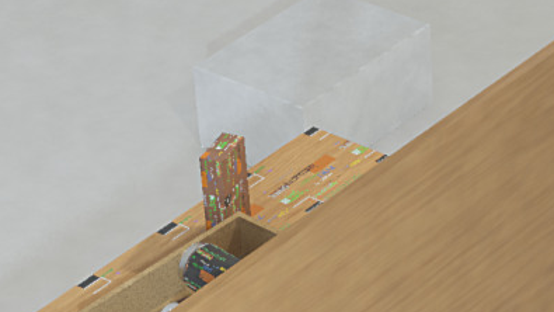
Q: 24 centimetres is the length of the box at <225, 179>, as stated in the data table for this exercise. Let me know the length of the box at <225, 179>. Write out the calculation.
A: True size = 24.0 cm (your figure)
Answer: 24.0 cm
